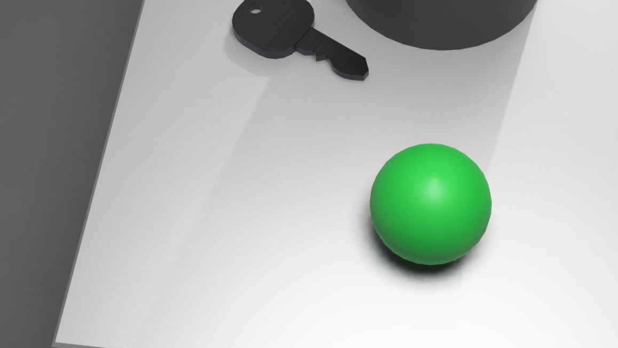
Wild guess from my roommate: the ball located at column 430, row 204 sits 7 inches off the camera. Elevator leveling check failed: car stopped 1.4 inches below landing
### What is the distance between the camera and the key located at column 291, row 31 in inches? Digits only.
11

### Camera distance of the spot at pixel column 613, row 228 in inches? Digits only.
10

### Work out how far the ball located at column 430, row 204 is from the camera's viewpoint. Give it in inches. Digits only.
9

